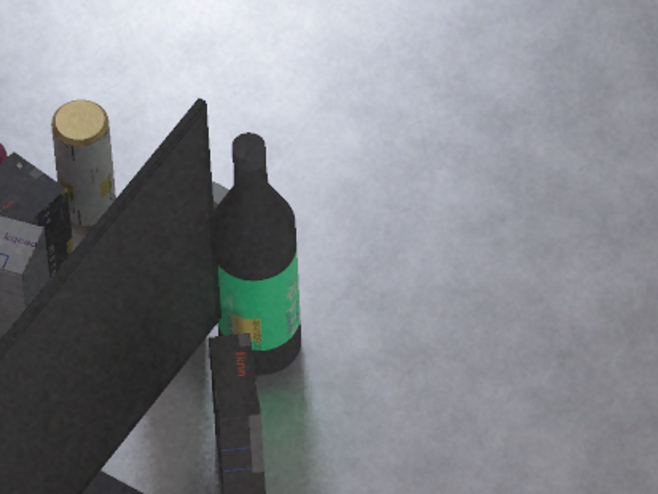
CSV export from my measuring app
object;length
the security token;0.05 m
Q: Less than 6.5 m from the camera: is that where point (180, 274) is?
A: yes
